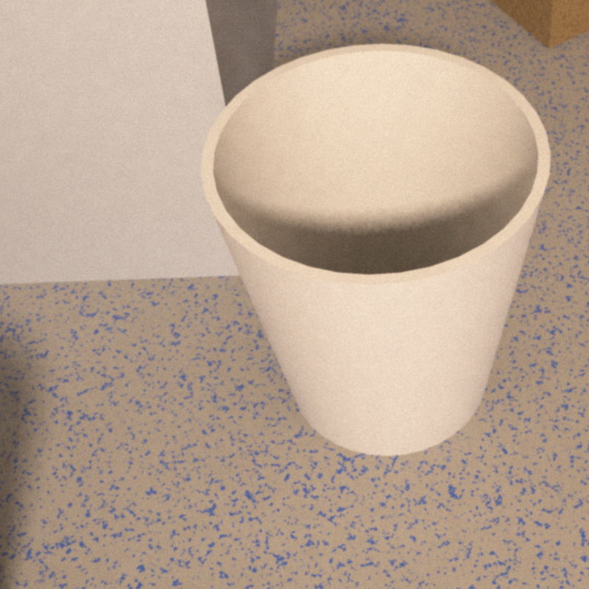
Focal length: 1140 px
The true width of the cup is 81 mm.
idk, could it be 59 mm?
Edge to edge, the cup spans 81 mm.
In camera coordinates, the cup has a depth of 344 mm.
